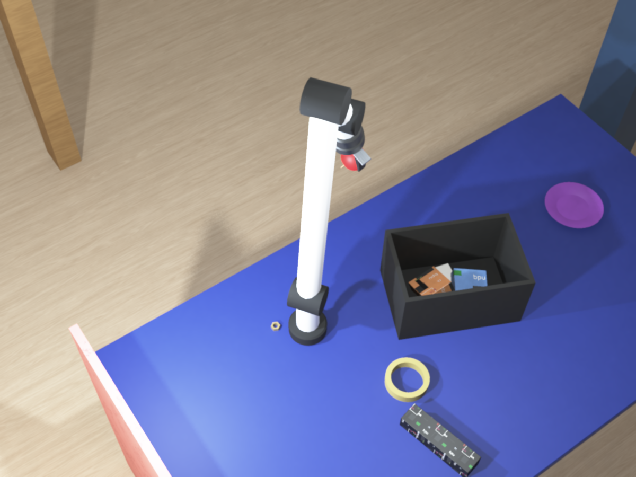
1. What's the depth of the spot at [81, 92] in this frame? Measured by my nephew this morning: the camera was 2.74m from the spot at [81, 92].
2.74m
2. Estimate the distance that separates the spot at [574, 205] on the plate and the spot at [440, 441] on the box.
0.62m
